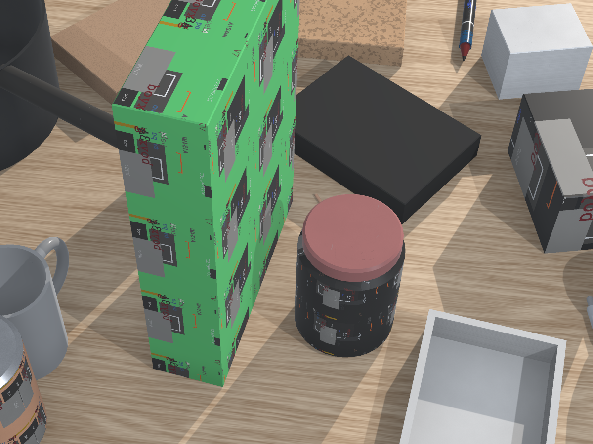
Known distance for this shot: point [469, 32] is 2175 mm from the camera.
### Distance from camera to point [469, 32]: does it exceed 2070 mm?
yes

